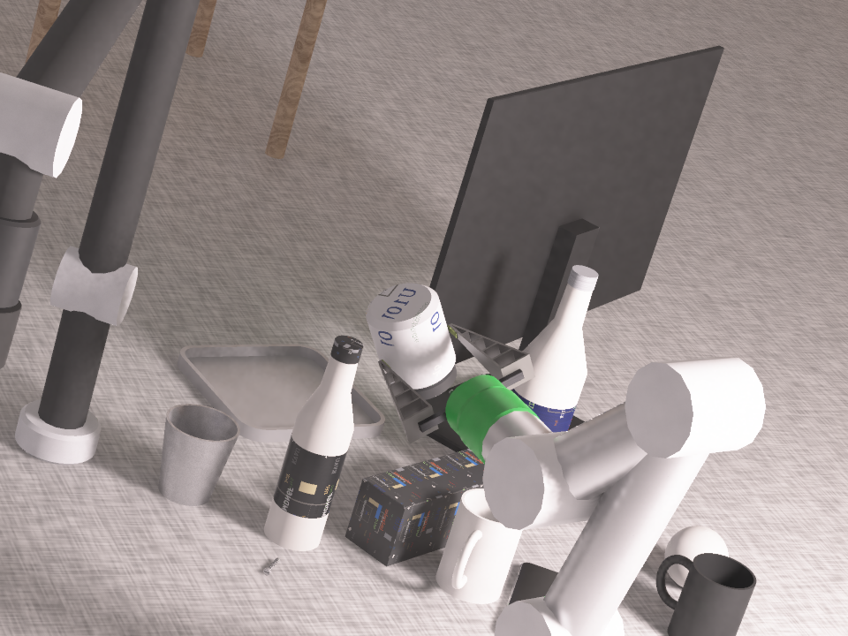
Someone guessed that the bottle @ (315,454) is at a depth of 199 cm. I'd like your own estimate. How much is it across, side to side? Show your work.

Distance from the camera ~ 243.4 cm
Edge pixels: (292, 434), (347, 451)
Apparent size = sqrt((347 - 292)**2 + (451 - 434)**2) = 58 px
Focal length ~ 2380 px
Actual size = distance from the camera * apparent size / focal length = 243.4 * 58 / 2380 = 5.9 cm
